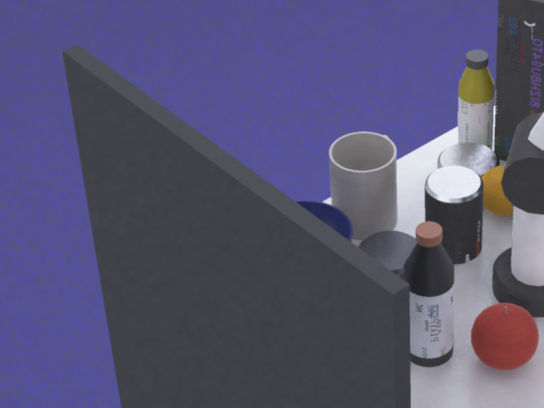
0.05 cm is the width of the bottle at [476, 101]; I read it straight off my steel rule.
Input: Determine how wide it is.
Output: That 0.05 cm doesn't fit this picture. I'd estimate 0.05 metres.
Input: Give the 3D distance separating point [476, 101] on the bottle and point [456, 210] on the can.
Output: 0.23 metres.
